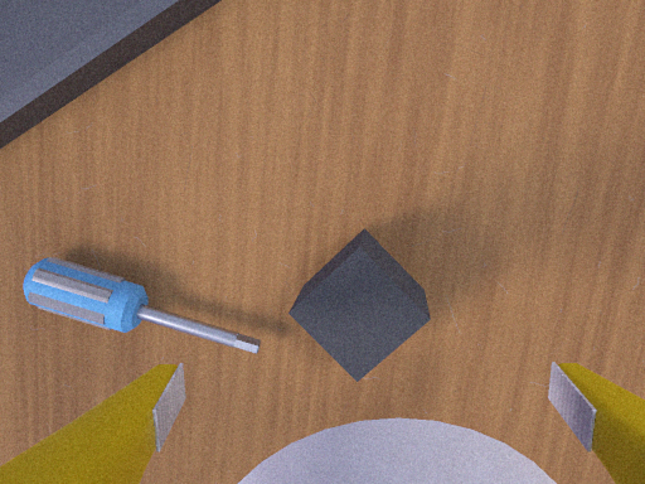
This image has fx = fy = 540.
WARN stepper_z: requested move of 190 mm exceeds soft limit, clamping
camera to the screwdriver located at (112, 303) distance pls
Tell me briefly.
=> The depth of the screwdriver located at (112, 303) is 216 mm.
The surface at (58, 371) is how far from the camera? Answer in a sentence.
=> Relative to the camera, the surface at (58, 371) sits at a depth of 249 mm.
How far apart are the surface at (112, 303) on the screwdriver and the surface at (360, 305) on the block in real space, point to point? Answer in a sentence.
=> Going straight from the surface at (112, 303) on the screwdriver to the surface at (360, 305) on the block covers 101 mm.
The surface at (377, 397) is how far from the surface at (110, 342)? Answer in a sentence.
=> The surface at (110, 342) and the surface at (377, 397) are 121 mm apart.
